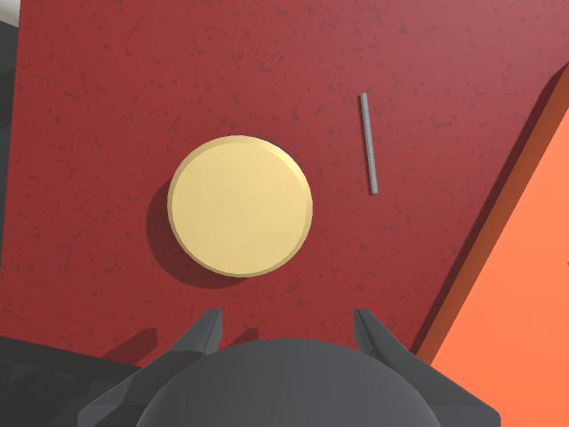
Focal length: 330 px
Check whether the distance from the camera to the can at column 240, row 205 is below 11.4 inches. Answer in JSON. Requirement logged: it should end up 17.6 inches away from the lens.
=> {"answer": true}
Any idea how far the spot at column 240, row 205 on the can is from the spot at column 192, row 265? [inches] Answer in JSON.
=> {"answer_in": 2.9}
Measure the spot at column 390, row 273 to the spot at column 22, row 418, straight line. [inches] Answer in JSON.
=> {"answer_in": 54.2}
